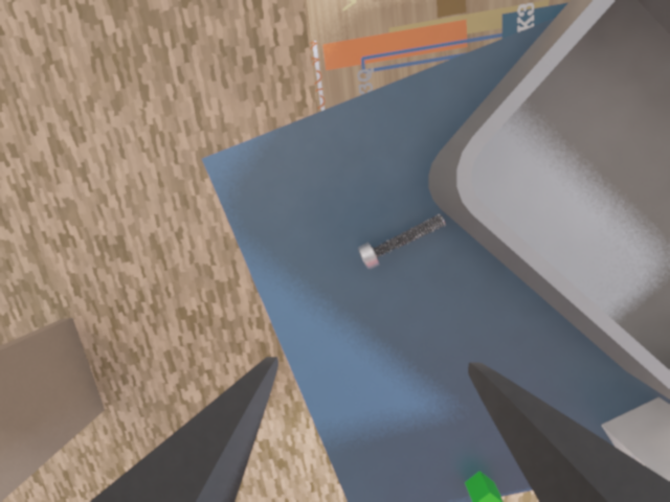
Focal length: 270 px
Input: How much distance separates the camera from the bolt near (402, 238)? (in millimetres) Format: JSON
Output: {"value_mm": 197}
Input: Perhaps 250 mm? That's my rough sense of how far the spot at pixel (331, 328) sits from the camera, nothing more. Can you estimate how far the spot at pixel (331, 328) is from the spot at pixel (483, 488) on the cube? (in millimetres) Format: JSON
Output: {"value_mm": 195}
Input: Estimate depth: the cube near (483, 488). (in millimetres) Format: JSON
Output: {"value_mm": 239}
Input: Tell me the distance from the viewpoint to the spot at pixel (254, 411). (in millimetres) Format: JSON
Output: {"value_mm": 73}
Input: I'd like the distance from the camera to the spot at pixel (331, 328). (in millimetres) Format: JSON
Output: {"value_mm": 230}
